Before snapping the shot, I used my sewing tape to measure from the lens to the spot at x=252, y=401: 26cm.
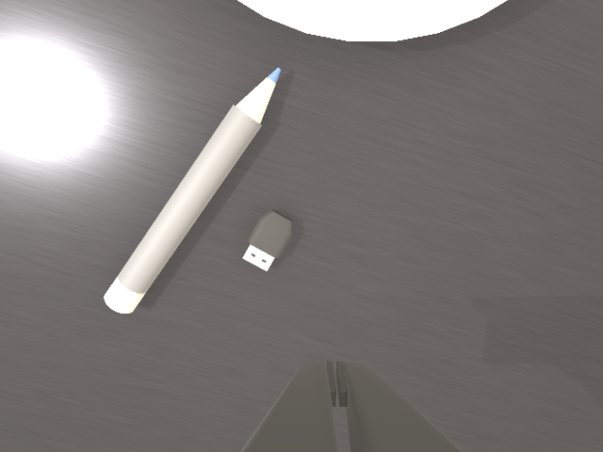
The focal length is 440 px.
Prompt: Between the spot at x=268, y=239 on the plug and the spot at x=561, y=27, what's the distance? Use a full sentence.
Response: Going straight from the spot at x=268, y=239 on the plug to the spot at x=561, y=27 covers 17.8cm.

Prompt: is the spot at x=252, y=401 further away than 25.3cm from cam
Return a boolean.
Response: True

